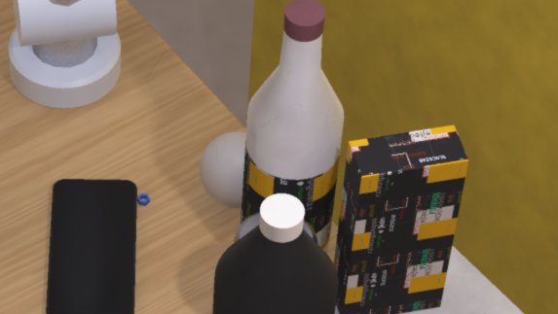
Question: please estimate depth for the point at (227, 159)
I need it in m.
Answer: 1.76

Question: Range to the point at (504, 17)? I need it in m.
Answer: 2.12

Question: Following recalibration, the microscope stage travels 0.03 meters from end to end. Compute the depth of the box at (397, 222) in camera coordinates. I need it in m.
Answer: 1.64

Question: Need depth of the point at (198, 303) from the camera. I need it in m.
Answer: 1.74

